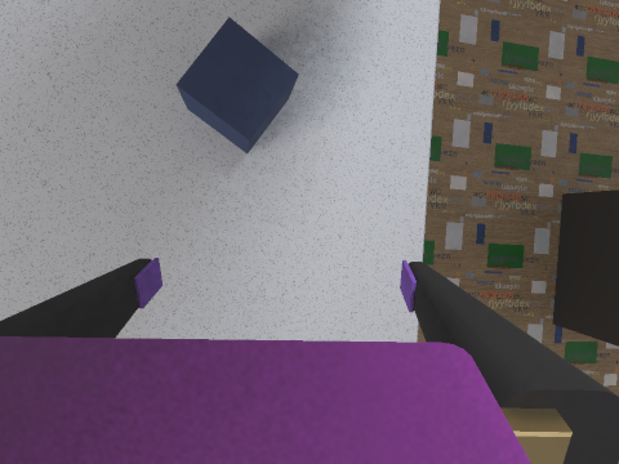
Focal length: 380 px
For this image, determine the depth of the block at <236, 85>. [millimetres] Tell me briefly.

About 256mm from the camera.

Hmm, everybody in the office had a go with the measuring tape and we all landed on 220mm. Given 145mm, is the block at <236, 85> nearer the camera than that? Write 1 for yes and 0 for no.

0

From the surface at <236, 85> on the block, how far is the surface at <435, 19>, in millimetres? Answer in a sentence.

I get 174mm.

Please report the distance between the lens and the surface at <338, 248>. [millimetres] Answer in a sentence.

It's 285mm away.

